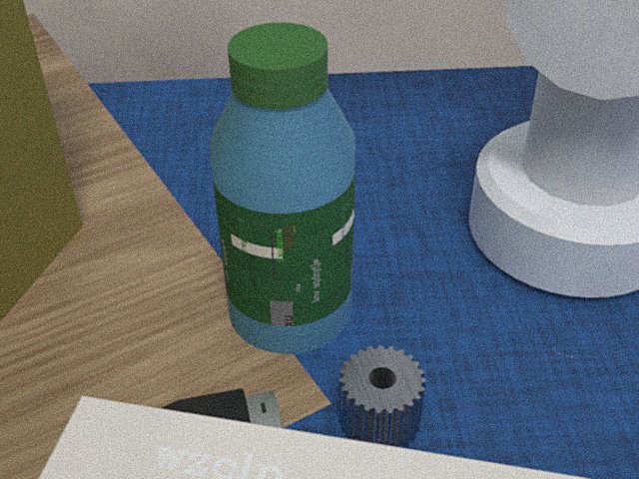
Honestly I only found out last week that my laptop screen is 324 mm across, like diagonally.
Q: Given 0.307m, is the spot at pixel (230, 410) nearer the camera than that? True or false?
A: true
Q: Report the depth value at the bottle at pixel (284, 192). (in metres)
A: Relative to the camera, the bottle at pixel (284, 192) sits at a depth of 0.245m.
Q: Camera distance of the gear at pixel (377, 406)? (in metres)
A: The gear at pixel (377, 406) is at a depth of 0.249m.
